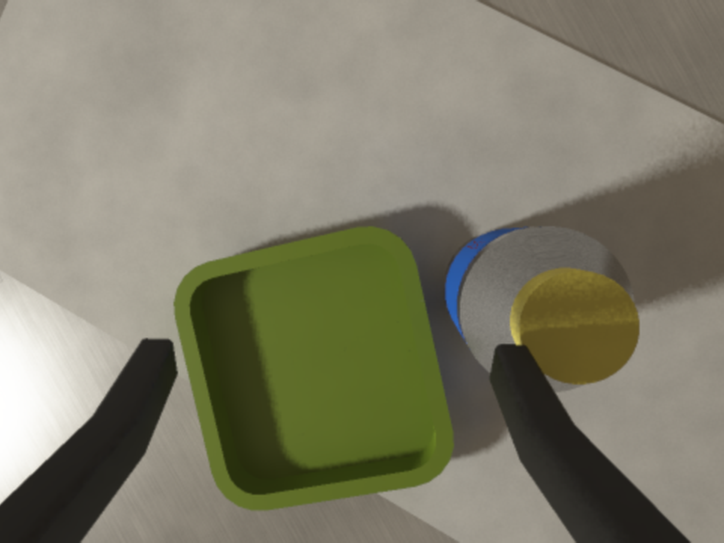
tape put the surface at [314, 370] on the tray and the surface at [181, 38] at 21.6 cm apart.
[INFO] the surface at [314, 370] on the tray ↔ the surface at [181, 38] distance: 21.6 cm
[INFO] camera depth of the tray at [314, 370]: 33.4 cm
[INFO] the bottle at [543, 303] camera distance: 18.7 cm
